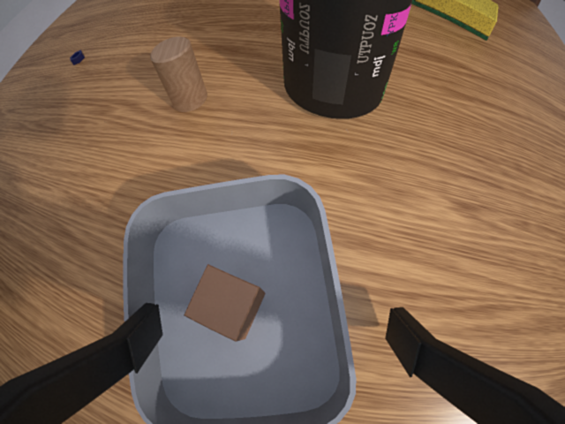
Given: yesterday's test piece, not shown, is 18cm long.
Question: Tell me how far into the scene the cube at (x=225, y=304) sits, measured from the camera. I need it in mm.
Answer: 117 millimetres.

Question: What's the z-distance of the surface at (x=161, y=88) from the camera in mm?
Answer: 208 millimetres.

